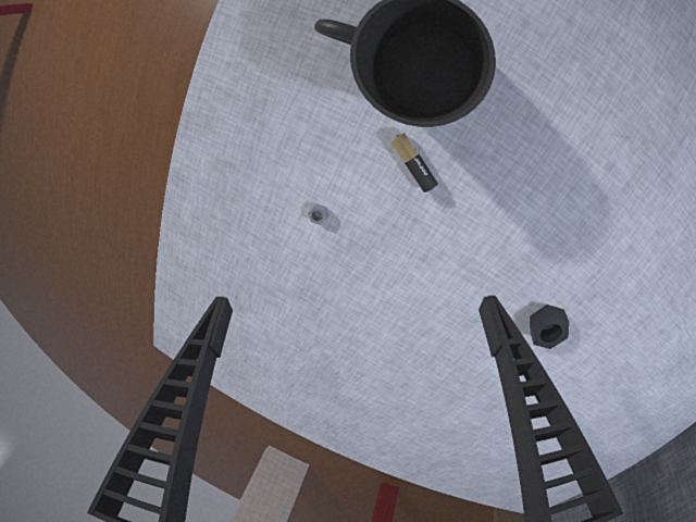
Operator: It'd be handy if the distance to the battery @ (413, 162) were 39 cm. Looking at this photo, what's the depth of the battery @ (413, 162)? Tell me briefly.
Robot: 24.6 cm from the camera.
